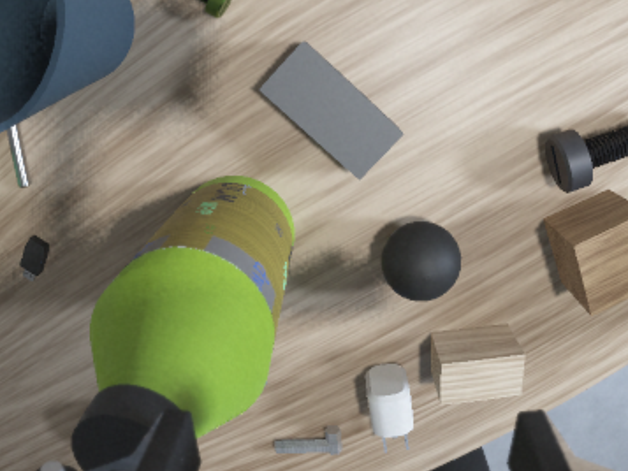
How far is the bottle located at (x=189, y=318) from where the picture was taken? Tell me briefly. Around 15 centimeters.
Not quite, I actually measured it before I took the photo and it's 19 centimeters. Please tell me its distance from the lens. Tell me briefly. Depth: 19 centimeters.
